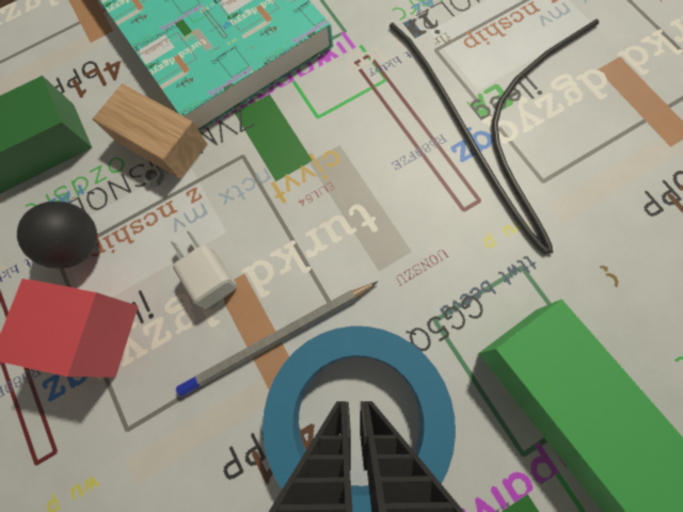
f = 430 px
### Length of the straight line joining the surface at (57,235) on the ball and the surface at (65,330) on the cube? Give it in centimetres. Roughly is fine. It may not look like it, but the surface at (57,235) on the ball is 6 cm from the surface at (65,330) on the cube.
6 cm.

